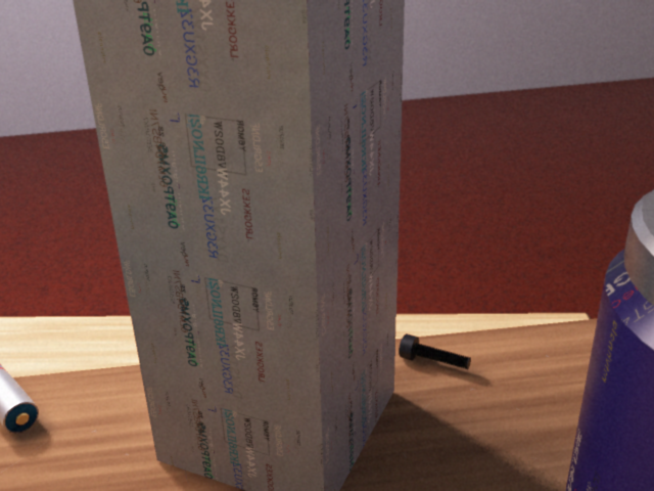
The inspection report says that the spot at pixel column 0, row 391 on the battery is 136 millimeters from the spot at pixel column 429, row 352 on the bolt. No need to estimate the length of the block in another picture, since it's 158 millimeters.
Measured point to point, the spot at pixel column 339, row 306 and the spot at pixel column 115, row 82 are 70 millimeters apart.
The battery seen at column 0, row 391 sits 217 millimeters from the camera.
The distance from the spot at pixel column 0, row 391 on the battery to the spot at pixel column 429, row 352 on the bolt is 136 millimeters.
